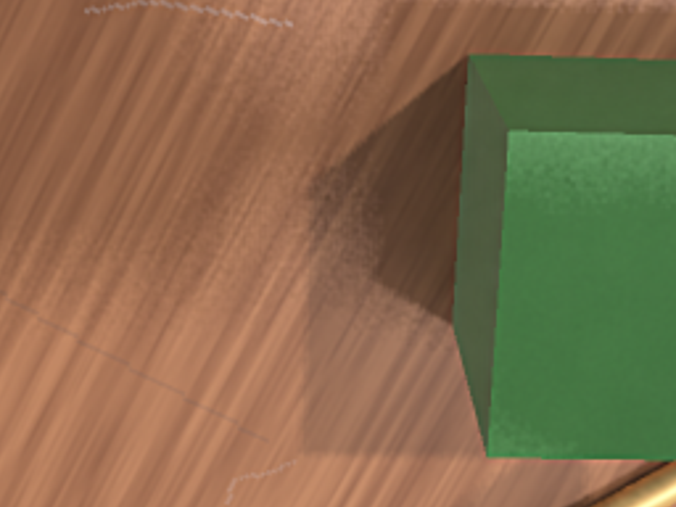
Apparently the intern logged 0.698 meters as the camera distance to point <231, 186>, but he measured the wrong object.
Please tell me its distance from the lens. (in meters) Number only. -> 0.188
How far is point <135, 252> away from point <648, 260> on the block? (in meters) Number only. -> 0.068
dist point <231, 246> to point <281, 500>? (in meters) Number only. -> 0.036
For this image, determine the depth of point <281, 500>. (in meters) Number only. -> 0.203
